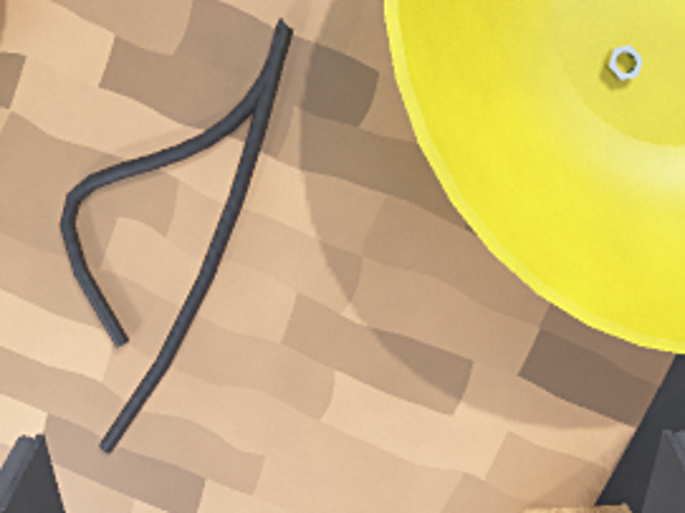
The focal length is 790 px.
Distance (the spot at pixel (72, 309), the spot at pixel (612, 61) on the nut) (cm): 18.8
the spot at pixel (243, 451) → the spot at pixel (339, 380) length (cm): 4.2
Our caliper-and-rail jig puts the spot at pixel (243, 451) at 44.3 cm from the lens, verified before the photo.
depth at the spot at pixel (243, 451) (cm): 44.3
